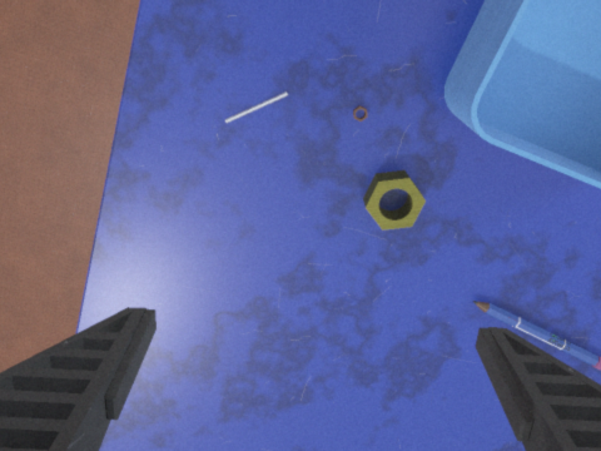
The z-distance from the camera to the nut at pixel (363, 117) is 41.5 cm.
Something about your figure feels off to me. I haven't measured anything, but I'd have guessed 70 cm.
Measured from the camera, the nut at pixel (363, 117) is 41.5 cm away.
